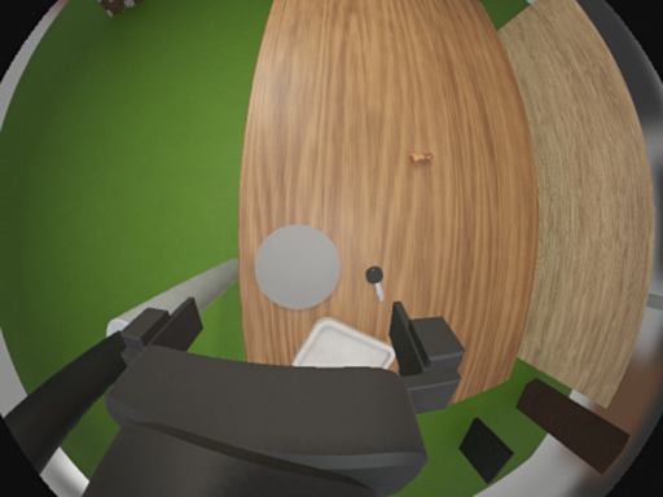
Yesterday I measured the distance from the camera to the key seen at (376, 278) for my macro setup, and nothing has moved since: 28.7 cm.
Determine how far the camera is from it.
28.7 cm
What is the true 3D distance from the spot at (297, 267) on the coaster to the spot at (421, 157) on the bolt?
21.7 cm
